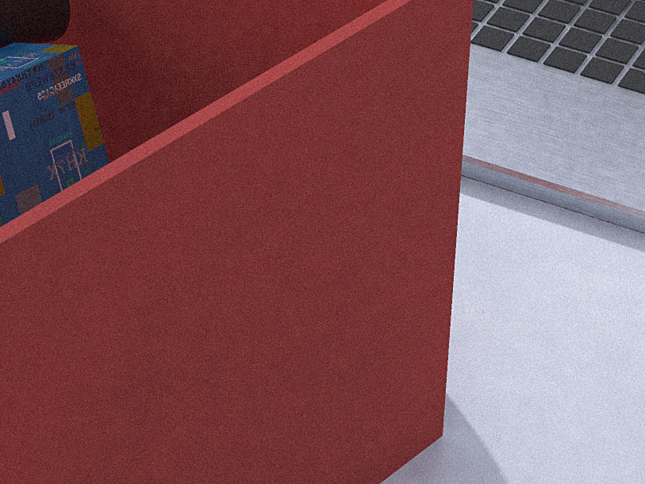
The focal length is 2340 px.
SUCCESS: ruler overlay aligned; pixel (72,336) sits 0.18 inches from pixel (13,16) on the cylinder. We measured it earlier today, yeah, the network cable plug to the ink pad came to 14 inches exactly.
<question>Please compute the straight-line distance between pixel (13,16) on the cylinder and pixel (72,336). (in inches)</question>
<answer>Roughly 8.9 inches. The 0.18 inches figure must have the wrong number or unit.</answer>
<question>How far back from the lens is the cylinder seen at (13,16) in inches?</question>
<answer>About 35.6 inches</answer>
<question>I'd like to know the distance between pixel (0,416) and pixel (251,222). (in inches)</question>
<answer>About 4.3 inches</answer>
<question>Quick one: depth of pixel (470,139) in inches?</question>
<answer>About 42.1 inches</answer>
